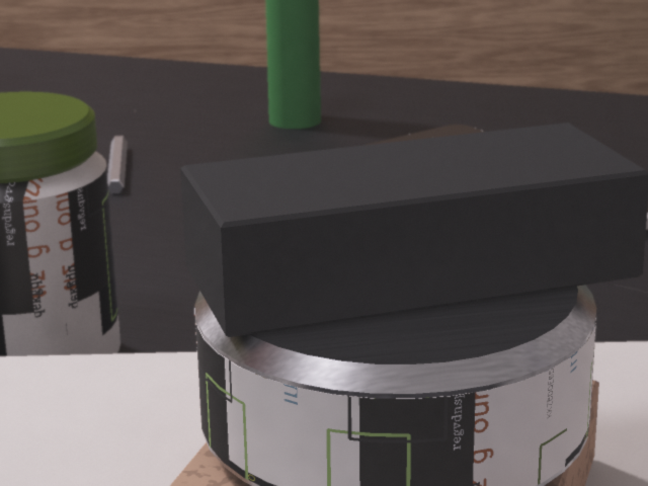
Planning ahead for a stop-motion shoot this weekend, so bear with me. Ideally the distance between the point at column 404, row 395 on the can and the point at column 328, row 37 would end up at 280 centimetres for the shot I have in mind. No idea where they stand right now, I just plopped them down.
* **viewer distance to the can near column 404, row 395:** 25.9 centimetres
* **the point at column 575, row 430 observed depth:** 28.4 centimetres
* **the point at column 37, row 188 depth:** 45.5 centimetres
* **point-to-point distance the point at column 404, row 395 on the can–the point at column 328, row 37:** 293.1 centimetres
